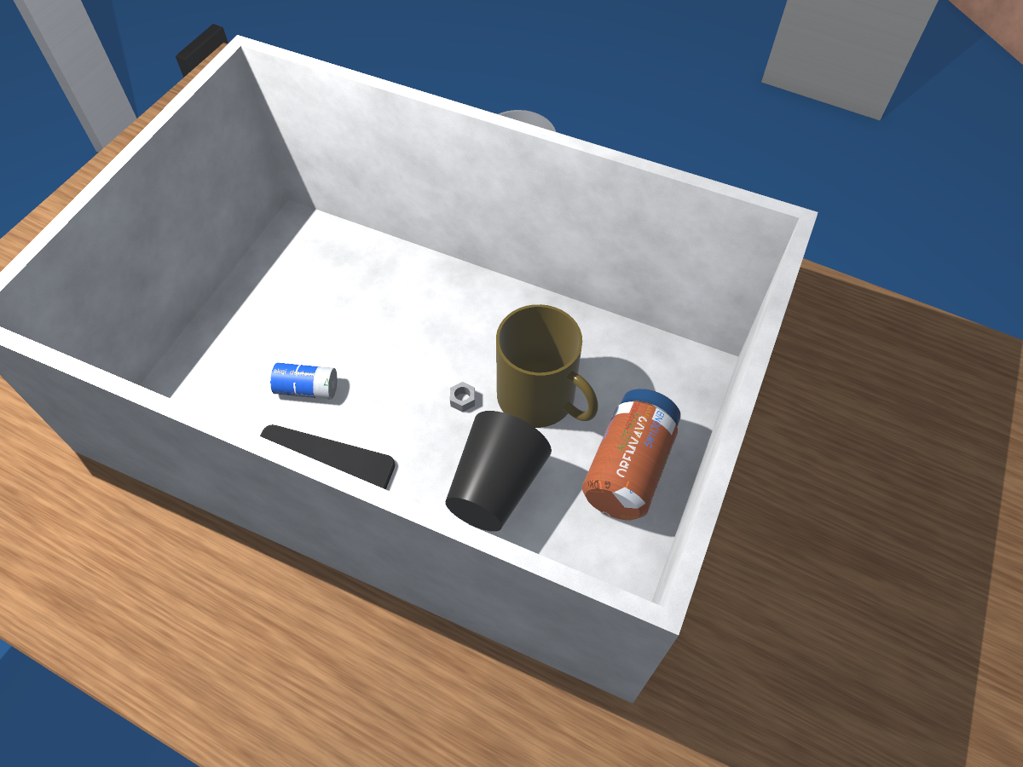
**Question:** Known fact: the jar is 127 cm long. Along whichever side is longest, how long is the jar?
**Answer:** 127 cm can't be right. It looks like about 127mm.

